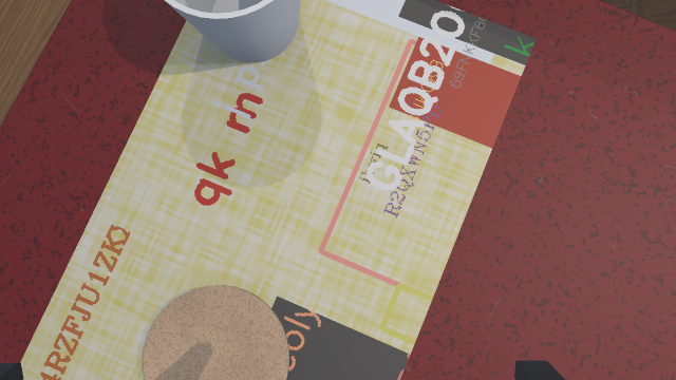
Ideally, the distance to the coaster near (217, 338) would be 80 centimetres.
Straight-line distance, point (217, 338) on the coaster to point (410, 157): 16 centimetres.
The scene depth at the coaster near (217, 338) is 36 centimetres.
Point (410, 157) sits 38 centimetres from the camera.
